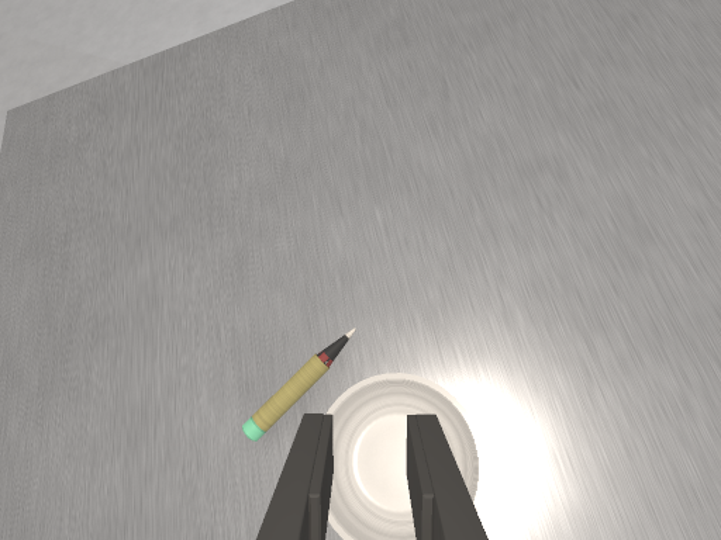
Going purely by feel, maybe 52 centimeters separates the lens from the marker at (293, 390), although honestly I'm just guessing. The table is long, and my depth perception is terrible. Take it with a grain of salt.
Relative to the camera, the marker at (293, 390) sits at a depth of 26.2 centimeters.
